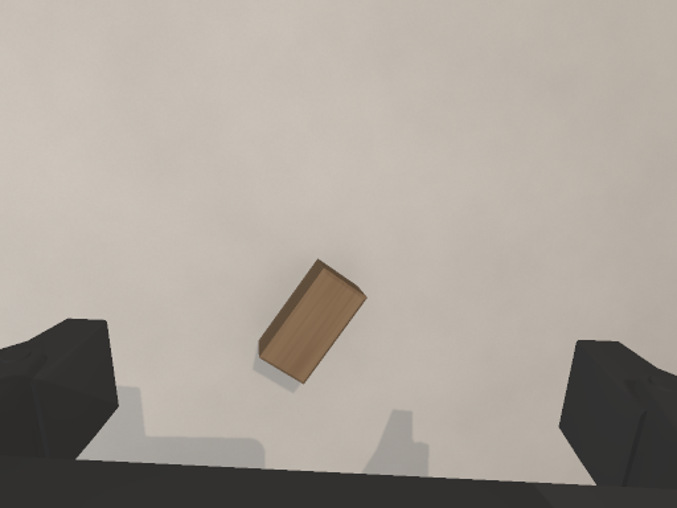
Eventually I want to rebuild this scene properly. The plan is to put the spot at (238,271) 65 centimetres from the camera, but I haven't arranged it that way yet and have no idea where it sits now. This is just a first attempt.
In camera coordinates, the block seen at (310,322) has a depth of 17 centimetres.
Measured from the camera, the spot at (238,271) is 19 centimetres away.
